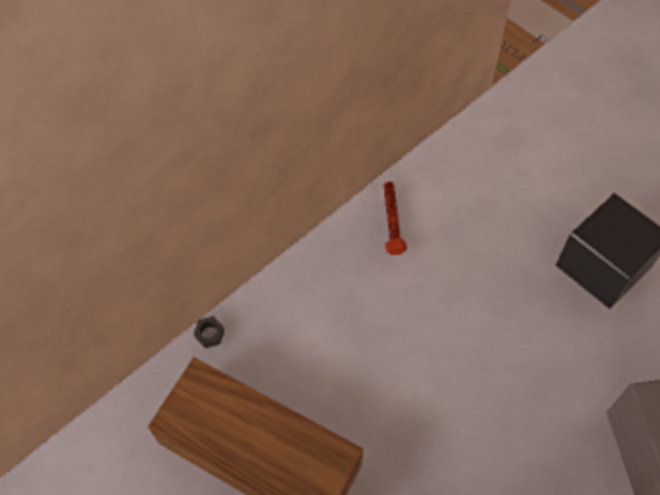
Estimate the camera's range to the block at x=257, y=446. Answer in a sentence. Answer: Along the camera's viewing axis, the block at x=257, y=446 is 13.8 inches out.
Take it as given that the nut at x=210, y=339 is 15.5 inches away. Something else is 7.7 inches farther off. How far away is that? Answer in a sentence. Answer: Going by the figure you gave, it's 23.2 inches.
